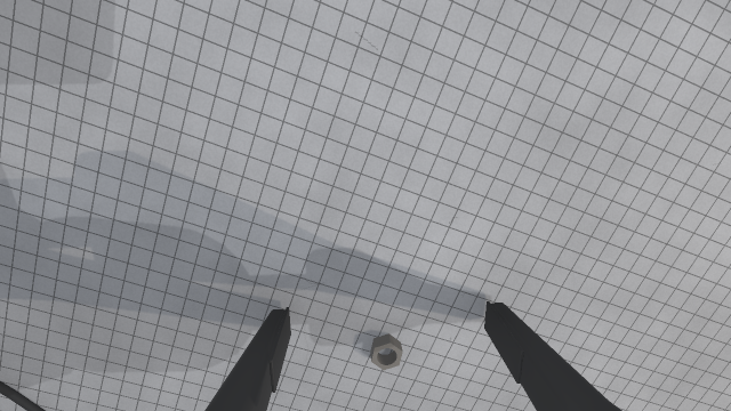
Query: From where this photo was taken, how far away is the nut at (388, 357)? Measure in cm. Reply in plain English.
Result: The distance from the camera to the nut at (388, 357) is 16.2 centimetres.
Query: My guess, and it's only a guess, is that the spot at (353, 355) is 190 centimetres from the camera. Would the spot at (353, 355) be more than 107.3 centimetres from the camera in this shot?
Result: No
